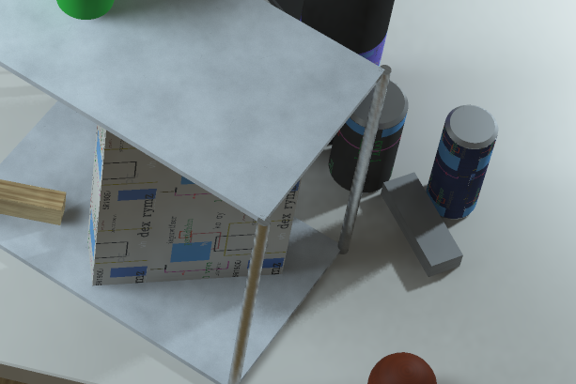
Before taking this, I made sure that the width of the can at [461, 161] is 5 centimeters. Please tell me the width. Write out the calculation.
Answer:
Actual span ≈ 5.0 cm (given)
Answer: 5.0 cm
